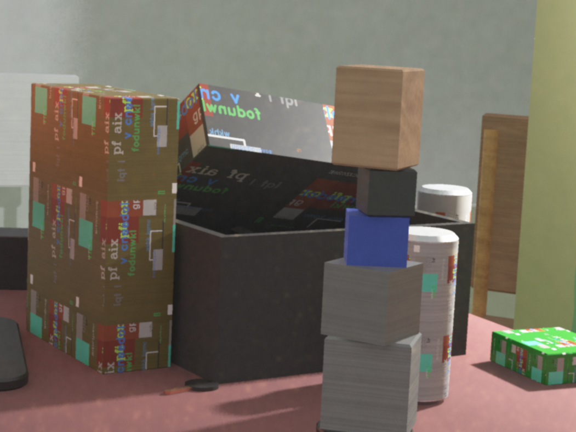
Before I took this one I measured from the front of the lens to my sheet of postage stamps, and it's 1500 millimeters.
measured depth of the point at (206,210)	1316 millimeters
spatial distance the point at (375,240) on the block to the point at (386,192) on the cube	28 millimeters
